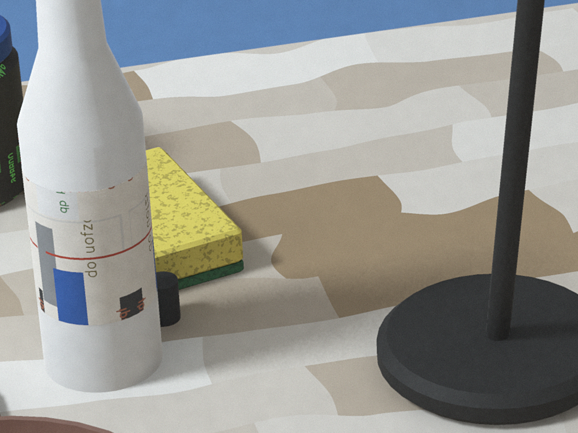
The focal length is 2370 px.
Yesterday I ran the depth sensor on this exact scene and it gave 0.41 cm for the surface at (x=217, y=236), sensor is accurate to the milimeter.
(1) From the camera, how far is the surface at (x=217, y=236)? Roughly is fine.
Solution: About 125 cm, going by the photo. Is 0.41 cm a typo?
